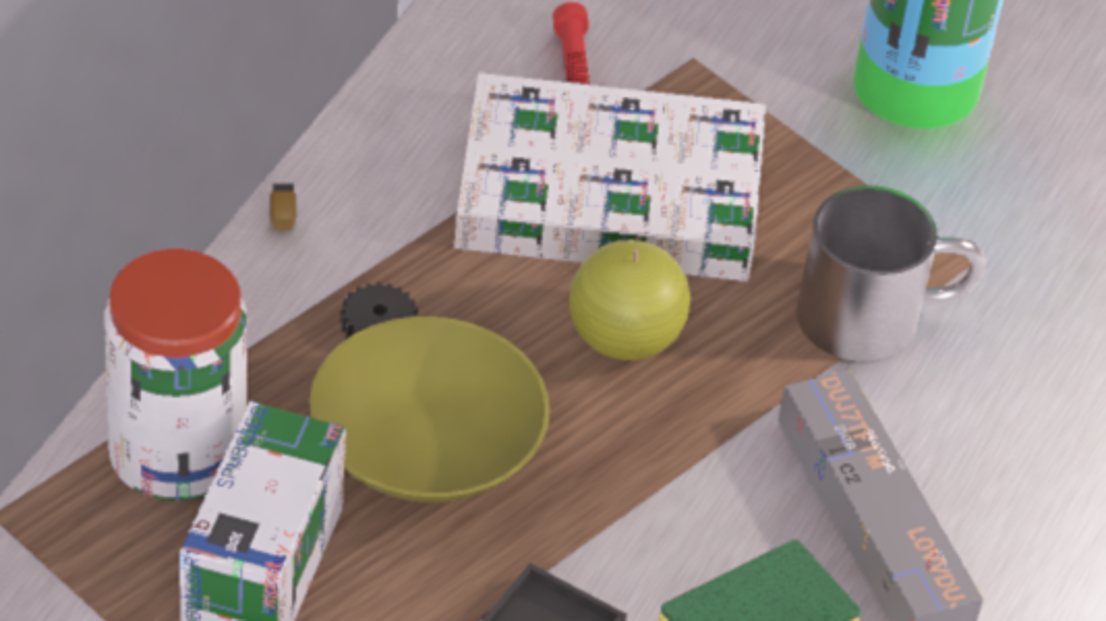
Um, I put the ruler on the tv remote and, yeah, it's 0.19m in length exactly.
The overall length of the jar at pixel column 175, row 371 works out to 0.16m.
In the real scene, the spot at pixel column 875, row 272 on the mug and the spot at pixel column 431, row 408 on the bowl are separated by 0.29m, point to point.
